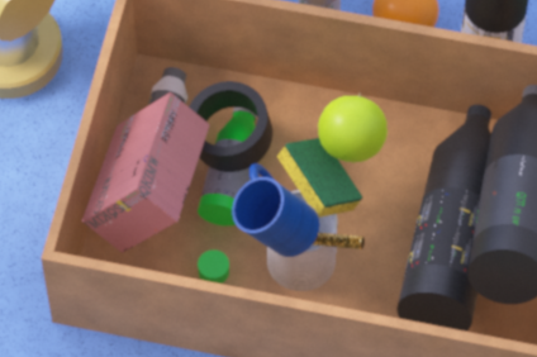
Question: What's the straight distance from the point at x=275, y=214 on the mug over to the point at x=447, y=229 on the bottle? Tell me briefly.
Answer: Straight line: 0.2 metres.

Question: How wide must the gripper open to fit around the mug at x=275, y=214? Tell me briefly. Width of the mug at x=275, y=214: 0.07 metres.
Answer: That's given as 0.07 metres.

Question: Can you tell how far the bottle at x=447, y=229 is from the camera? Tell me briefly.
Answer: It's 3.07 metres away.

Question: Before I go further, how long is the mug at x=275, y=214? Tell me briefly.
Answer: It's 0.11 metres long.

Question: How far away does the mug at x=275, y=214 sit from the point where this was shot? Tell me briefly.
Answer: The camera is 3.1 metres from the mug at x=275, y=214.

